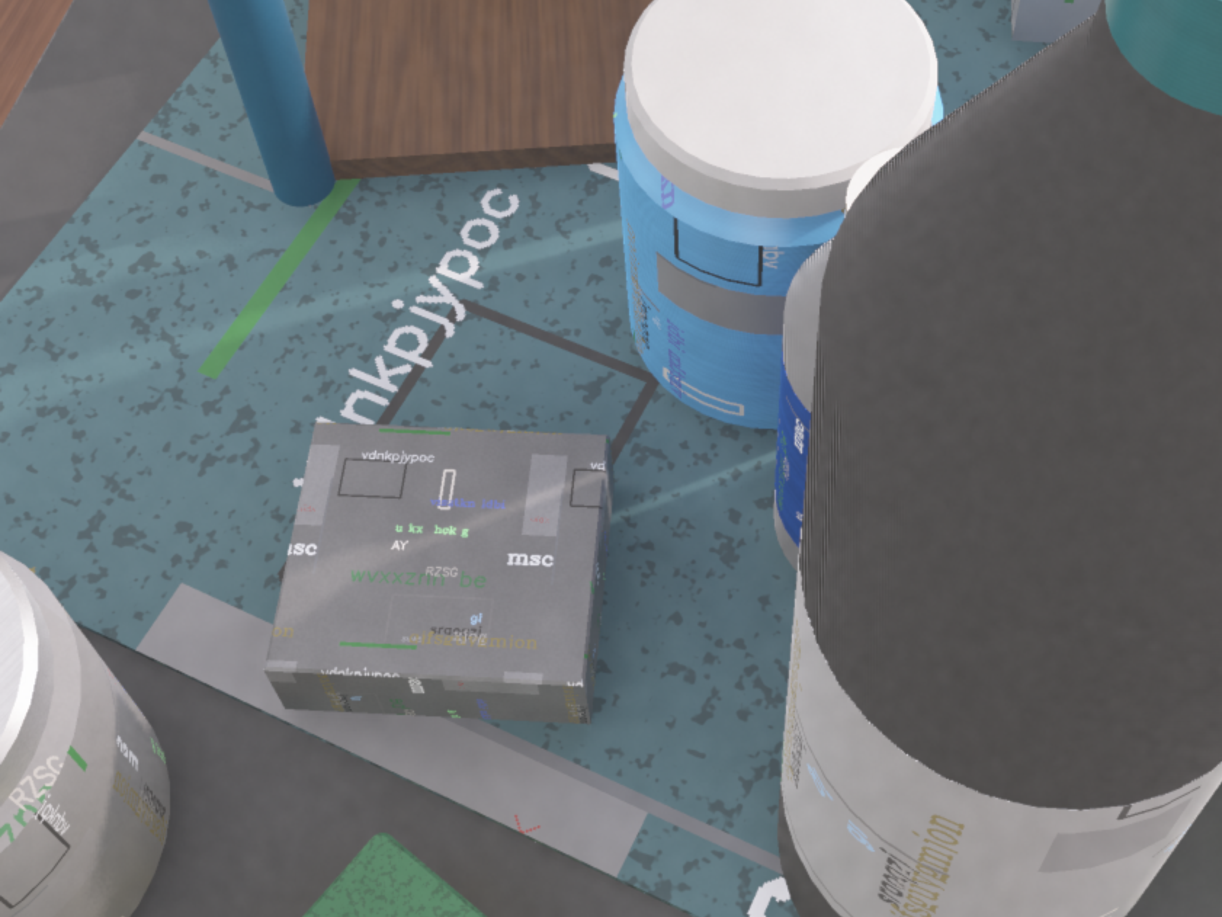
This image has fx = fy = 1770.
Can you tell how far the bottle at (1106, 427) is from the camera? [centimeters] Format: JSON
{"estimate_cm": 21.3}
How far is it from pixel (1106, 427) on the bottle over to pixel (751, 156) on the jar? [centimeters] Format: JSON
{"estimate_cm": 21.2}
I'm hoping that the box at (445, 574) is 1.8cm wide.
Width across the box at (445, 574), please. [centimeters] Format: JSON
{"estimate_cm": 8.1}
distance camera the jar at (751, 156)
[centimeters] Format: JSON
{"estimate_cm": 41.5}
